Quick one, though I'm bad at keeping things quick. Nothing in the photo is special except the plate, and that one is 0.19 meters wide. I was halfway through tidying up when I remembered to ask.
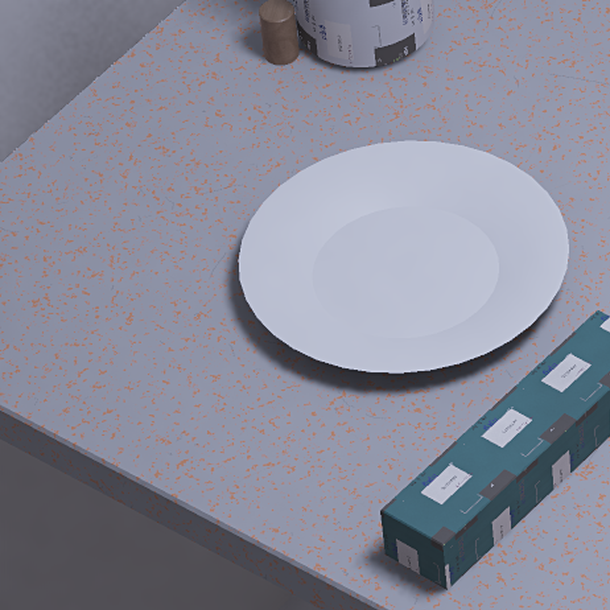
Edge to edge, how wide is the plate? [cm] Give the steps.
True span ~ 19.0 cm (as stated)
There's nothing to calculate: the width is 19.0 cm.
